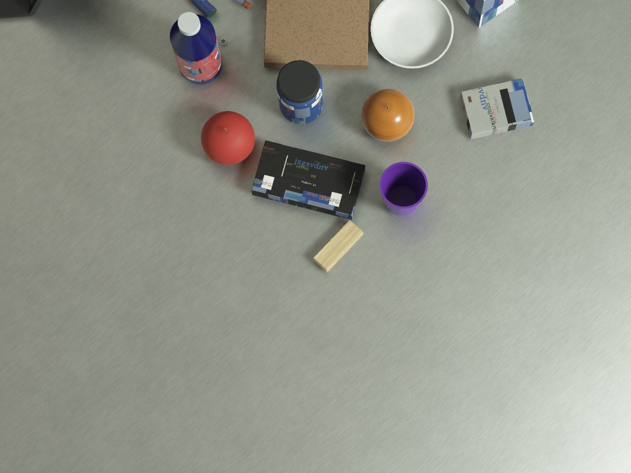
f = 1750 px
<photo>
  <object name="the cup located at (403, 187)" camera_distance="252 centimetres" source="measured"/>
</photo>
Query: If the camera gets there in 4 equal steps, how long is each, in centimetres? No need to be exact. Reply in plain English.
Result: It works out to 63 centimetres.
